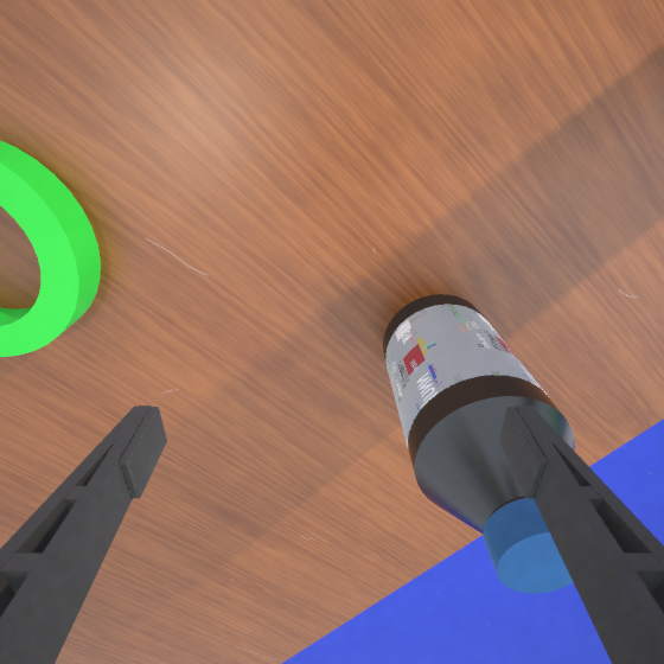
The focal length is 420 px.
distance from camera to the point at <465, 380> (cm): 17
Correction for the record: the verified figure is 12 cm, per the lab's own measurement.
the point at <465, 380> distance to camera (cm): 12
